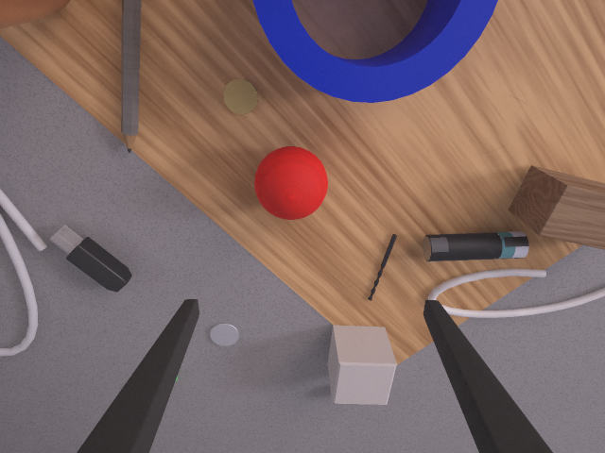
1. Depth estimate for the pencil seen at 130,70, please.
about 21.4 cm
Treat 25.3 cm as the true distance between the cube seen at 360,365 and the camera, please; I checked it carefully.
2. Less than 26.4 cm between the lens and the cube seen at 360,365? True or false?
true
